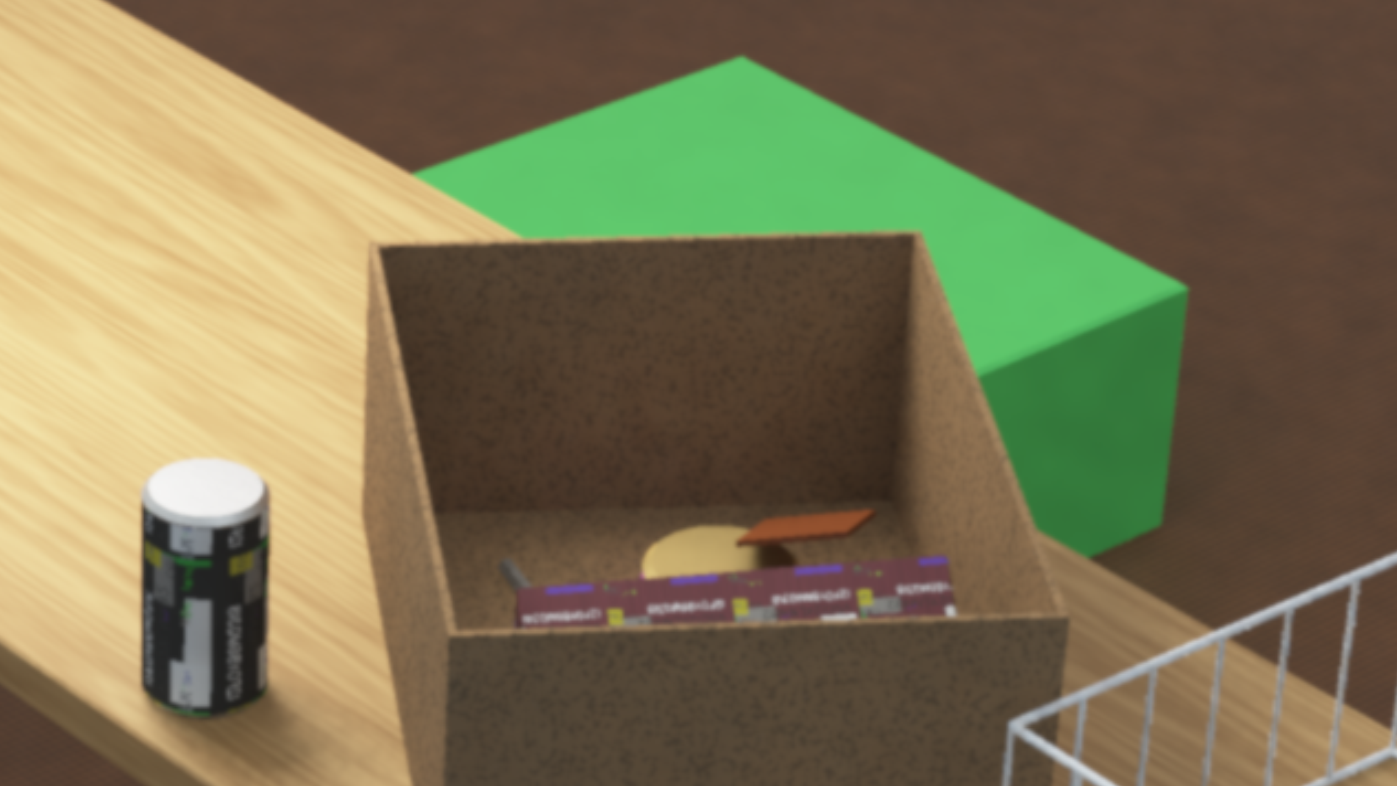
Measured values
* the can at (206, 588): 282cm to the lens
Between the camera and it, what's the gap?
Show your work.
Depth = 282.0 cm (from the question)
No estimate is needed, so the answer is 282.0 cm.
